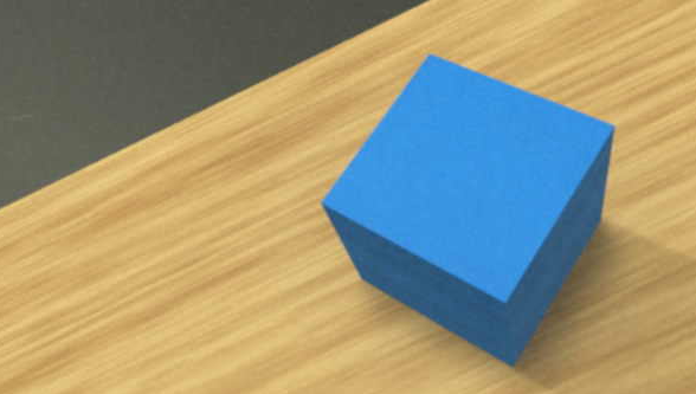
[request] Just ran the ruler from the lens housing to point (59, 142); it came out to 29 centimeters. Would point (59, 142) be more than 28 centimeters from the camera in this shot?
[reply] yes
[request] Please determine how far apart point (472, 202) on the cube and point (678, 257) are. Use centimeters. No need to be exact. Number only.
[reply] 7
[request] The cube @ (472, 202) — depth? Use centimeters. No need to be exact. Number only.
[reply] 18
